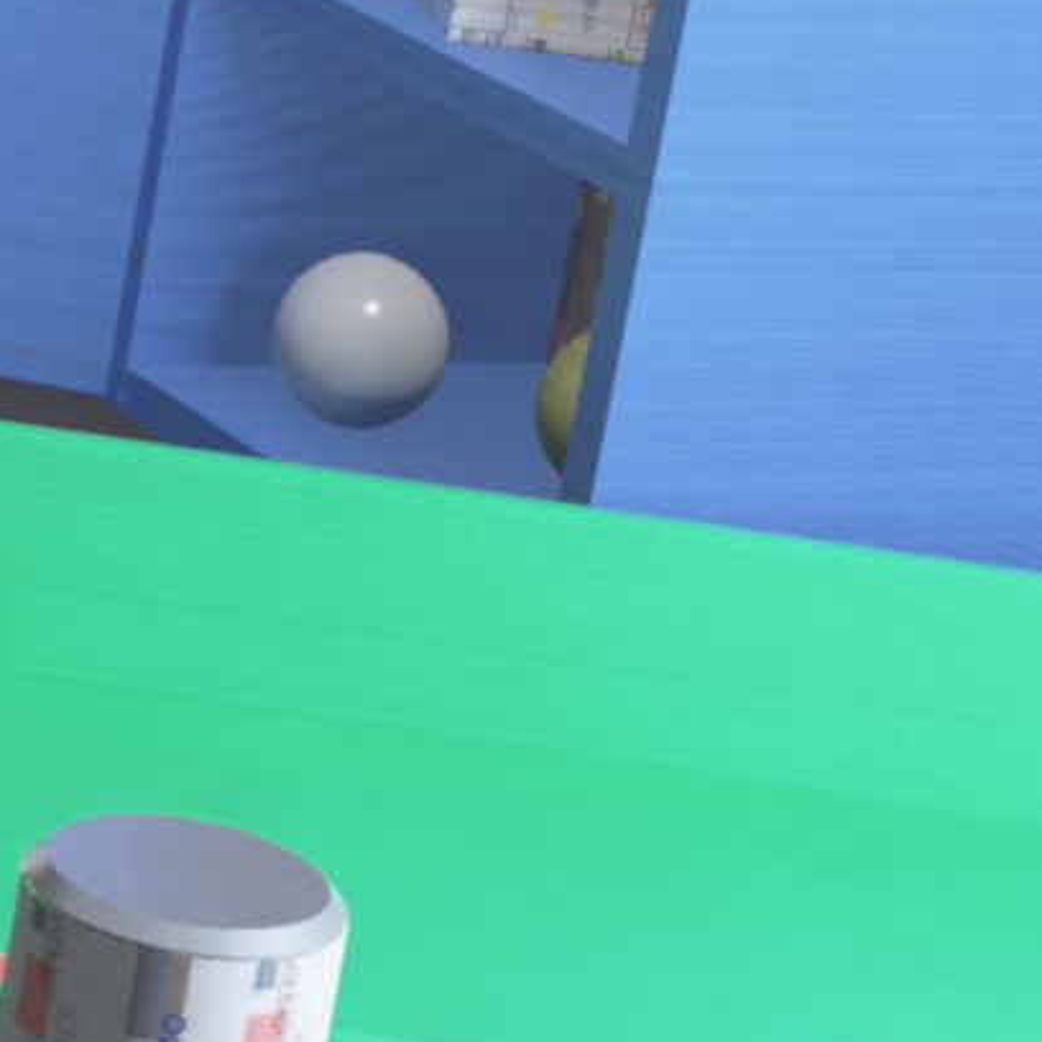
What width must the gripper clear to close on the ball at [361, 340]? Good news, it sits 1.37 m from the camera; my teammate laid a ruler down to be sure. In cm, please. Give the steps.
Distance: about 137.0 cm, as given
Endpoints: (274, 340), (448, 340)
Apparent size = 448 - 274 = 174 px
Focal length: about 5560 px
Real size = distance * apparent size / focal length = 137.0 * 174 / 5560 = 4.3 cm
